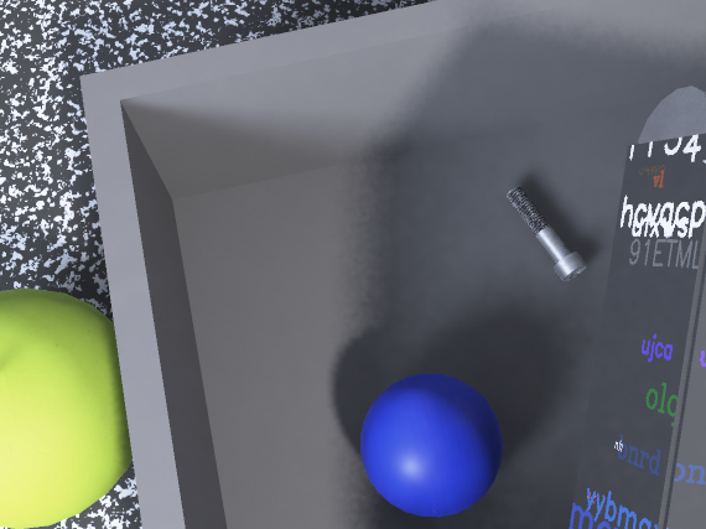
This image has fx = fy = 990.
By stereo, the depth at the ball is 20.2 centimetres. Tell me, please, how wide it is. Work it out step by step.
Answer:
Distance = 20.2 cm, as given
Opposite edges: (361, 444), (502, 444)
Size in the image = 502 − 361 = 141 px
Real size = distance × size in the image / focal length = 20.2 × 141 / 990 = 2.9 cm
